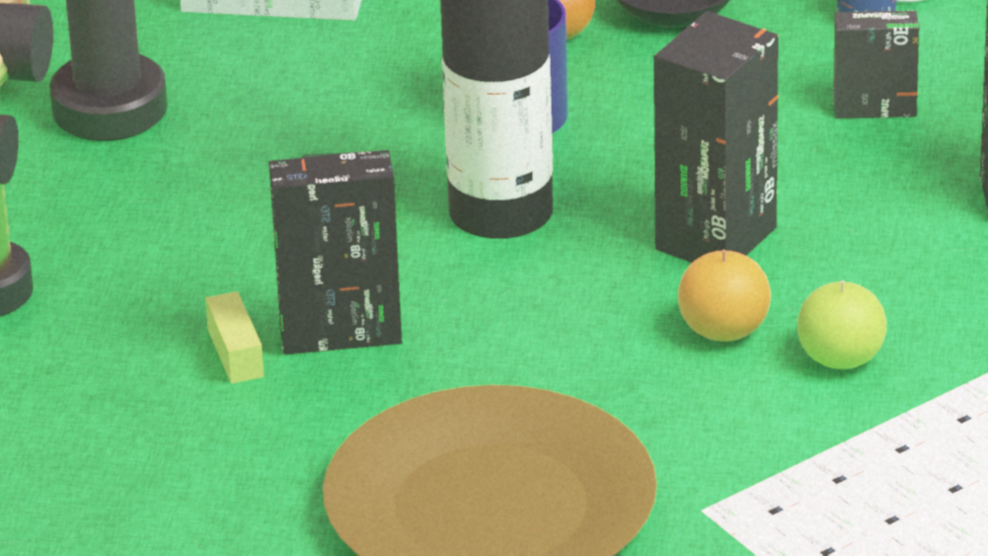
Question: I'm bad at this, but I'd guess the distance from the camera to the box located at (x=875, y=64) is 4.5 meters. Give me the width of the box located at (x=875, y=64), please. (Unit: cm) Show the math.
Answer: Depth: about 374.5 cm
Edge pixels: (833, 64), (918, 64)
Apparent size = 918 - 833 = 85 px
Focal length: about 4390 px
Actual size = depth * apparent size / focal length = 374.5 * 85 / 4390 = 7.3 cm
